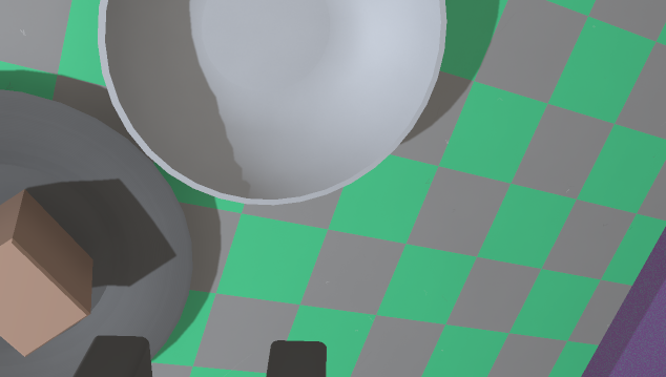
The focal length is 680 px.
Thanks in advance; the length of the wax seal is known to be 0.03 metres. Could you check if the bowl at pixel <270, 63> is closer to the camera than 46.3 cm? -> yes
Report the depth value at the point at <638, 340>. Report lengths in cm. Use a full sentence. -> The camera depth at the point at <638, 340> is 151.2 cm.
